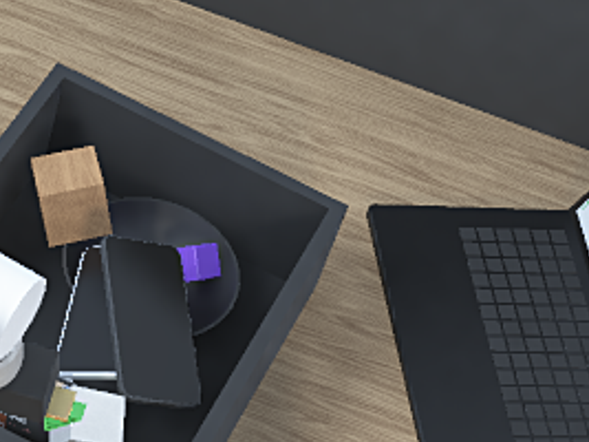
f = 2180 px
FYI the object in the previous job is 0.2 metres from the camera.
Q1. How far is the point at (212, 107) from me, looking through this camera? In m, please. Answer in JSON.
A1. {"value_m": 2.18}

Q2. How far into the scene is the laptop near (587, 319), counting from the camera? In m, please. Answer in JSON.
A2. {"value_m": 2.11}

